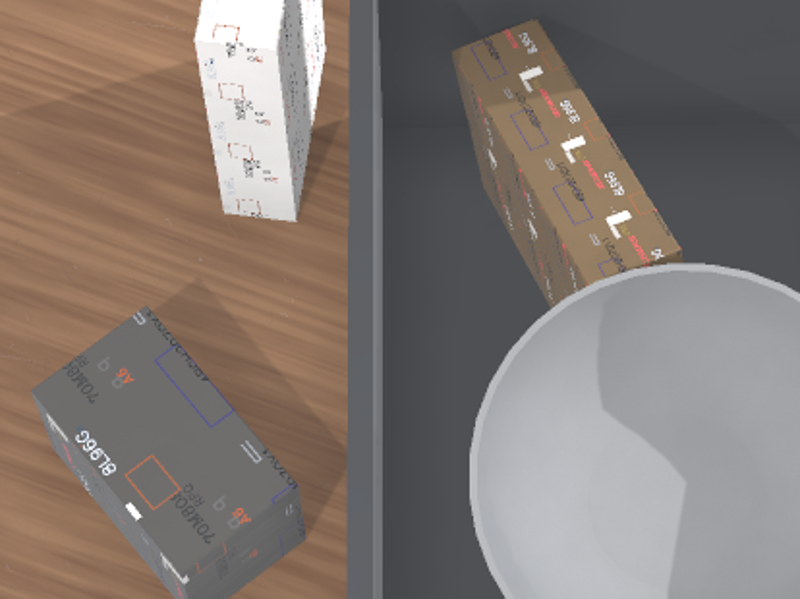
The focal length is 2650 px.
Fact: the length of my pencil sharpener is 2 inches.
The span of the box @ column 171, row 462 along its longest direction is 5 inches.
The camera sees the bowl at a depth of 43 inches.
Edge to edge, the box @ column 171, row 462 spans 3 inches.
